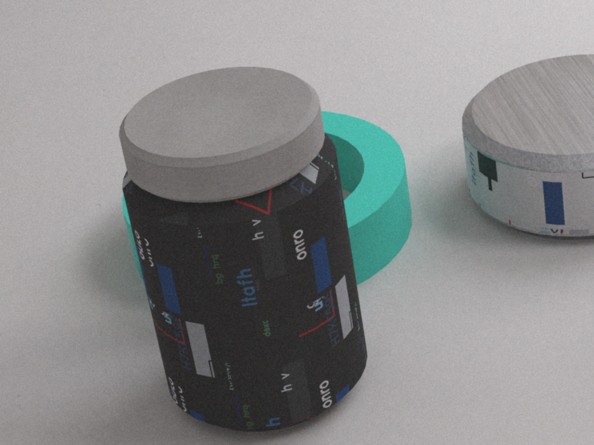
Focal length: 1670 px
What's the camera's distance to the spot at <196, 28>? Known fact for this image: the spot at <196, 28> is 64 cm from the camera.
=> 64 cm
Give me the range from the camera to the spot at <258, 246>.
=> about 38.8 cm
